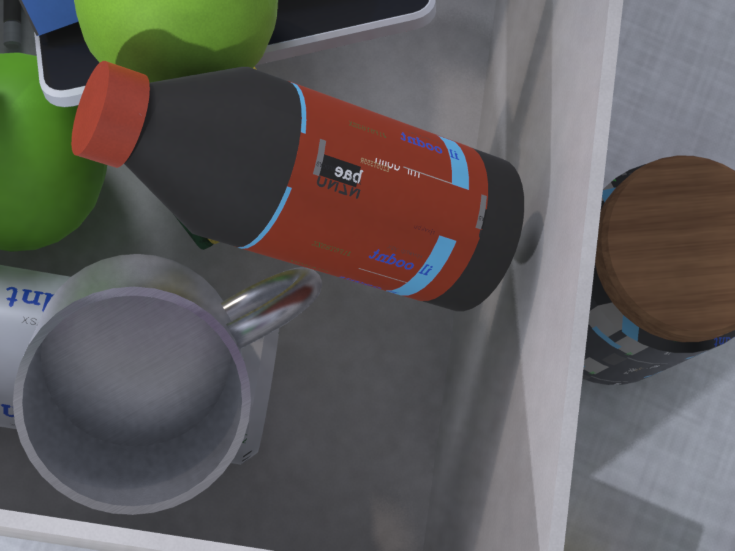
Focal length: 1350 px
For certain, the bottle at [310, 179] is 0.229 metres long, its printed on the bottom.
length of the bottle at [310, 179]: 0.229 metres
